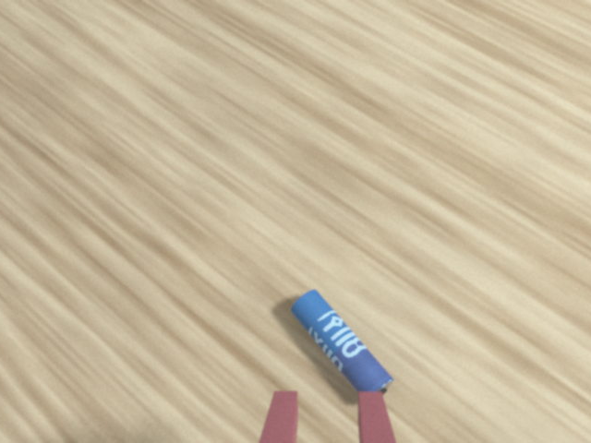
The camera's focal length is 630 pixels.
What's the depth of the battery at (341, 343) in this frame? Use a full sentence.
Along the camera's viewing axis, the battery at (341, 343) is 25.4 cm out.

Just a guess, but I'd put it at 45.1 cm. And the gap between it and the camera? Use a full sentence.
The distance from the camera to the battery at (341, 343) is 25.4 cm.

